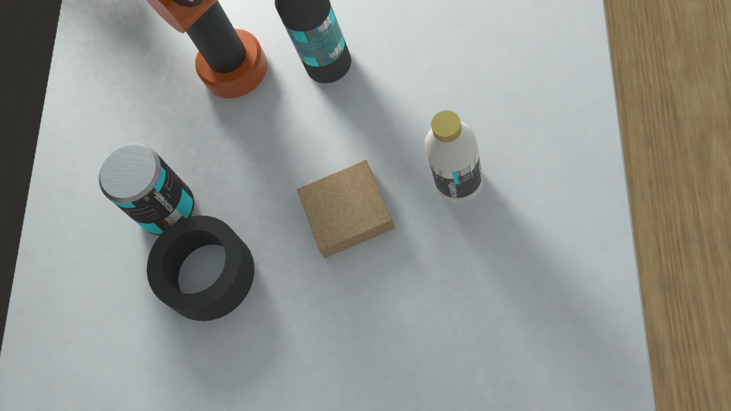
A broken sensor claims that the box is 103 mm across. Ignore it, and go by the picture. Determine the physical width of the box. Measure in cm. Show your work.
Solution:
Distance ≈ 99.0 cm
Edge pixels: (309, 224), (380, 194)
Size in pixels = sqrt((380 - 309)^2 + (224 - 194)^2) = 77 px
Focal length ≈ 860 px
Actual size = distance * size in pixels / focal length = 99.0 * 77 / 860 = 8.9 cm
